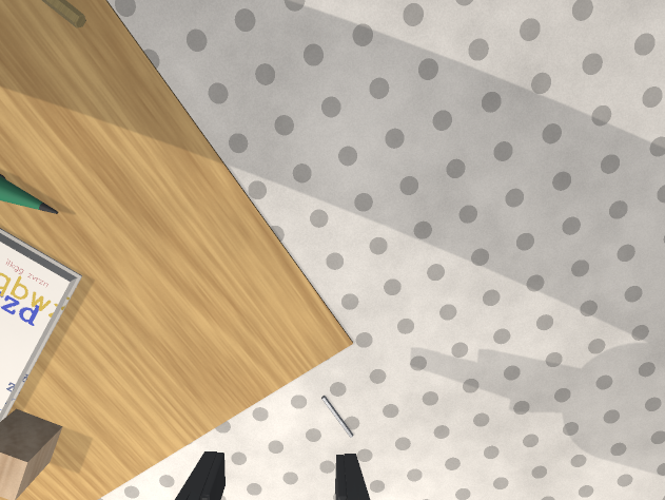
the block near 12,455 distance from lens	8.2 in
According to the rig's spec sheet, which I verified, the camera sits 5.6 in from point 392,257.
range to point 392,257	5.6 in
